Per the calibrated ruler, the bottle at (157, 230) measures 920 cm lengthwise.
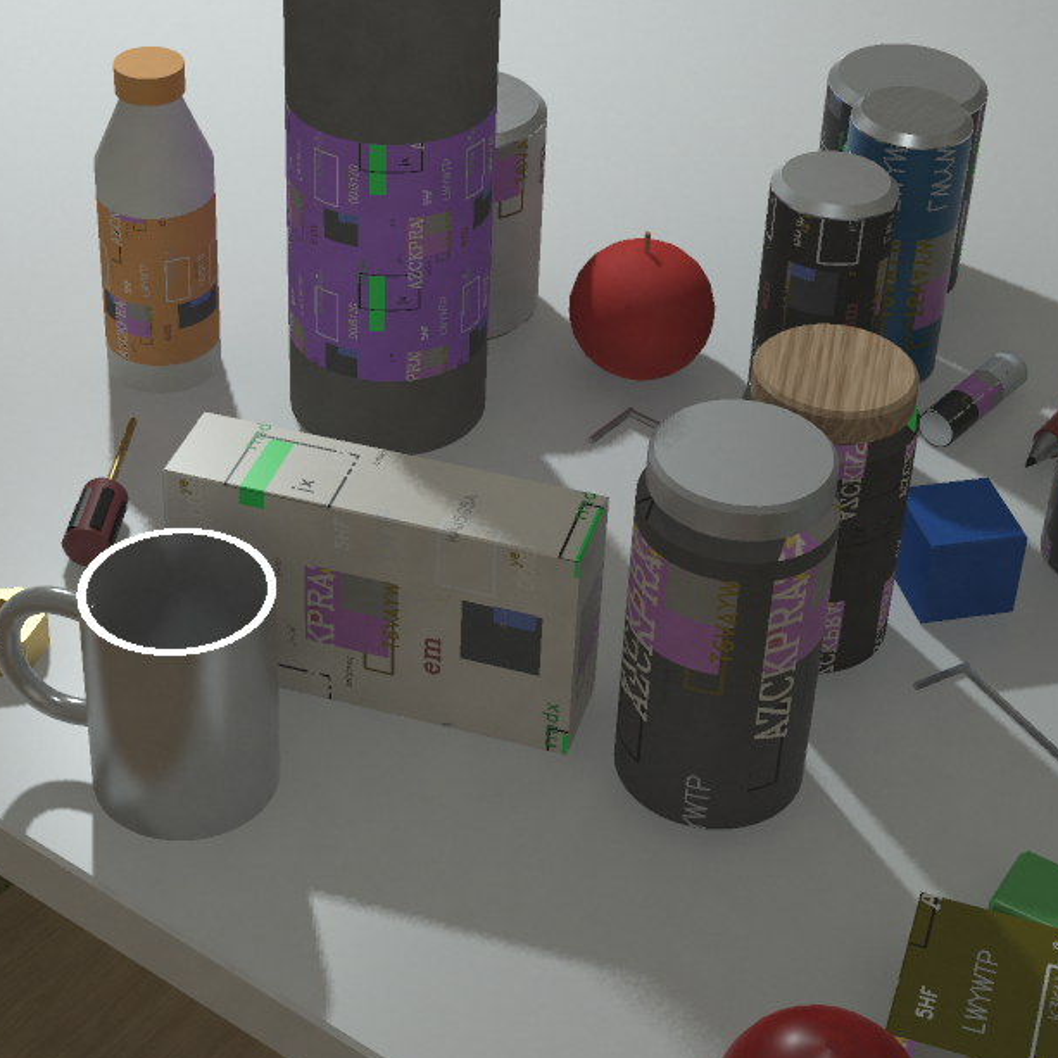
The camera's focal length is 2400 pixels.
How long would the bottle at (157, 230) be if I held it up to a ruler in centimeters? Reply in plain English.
About 15.9 cm, going by the photo. Is 920 cm a typo?

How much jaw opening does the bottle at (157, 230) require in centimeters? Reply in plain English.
I'd say 5 cm.

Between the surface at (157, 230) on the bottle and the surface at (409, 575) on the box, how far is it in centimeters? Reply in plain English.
Close to 23.9 cm.

